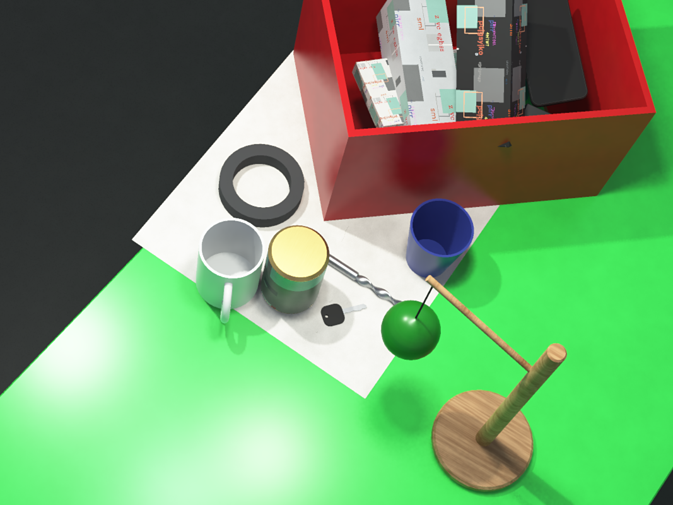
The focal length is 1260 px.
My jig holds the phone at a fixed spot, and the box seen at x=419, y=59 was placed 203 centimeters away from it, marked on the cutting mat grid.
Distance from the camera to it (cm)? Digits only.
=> 203
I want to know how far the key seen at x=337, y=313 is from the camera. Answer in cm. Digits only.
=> 205
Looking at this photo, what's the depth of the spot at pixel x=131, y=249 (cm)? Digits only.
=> 335
